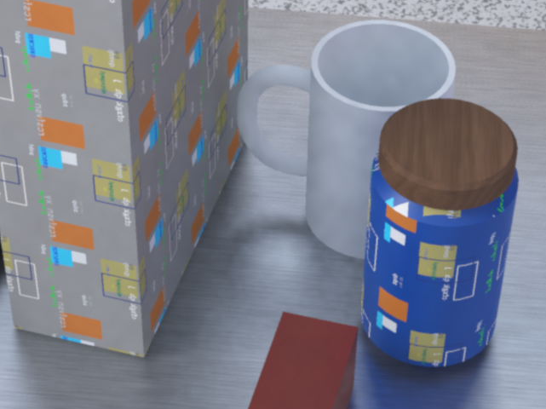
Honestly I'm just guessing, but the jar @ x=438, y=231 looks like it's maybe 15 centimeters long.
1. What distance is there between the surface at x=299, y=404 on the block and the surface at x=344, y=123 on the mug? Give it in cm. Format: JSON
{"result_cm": 13.6}
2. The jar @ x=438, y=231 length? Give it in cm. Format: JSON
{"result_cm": 12.4}
